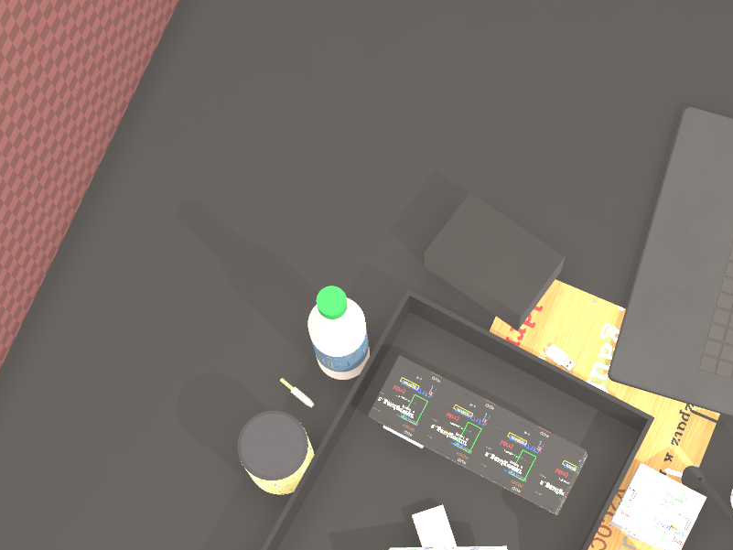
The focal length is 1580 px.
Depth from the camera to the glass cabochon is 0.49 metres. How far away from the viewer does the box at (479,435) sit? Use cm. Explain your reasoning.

Real size ≈ 22.5 cm
Endpoints: (382, 385), (573, 483)
Apparent size = √((573 − 382)² + (483 − 385)²) = 215 px
Distance = focal length × real size / apparent size = 1580 × 22.5 / 215 = 165.3 cm
